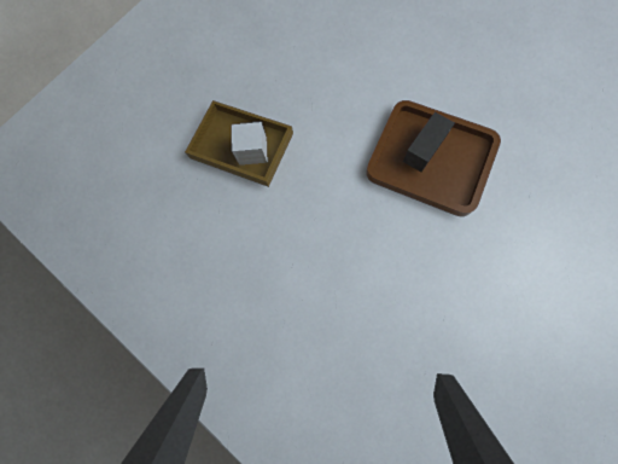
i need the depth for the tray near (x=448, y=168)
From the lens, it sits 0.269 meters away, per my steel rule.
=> 0.269 meters
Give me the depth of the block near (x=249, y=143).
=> 0.259 meters
